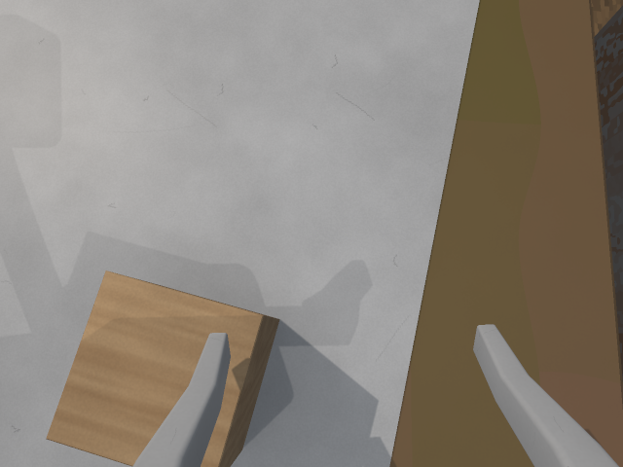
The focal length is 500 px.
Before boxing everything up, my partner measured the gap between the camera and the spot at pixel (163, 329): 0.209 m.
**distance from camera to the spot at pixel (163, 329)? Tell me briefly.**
Based on your figure, 0.209 m.

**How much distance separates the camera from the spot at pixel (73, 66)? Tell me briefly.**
Depth: 0.314 m.

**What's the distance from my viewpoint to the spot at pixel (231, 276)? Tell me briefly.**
The depth is 0.285 m.

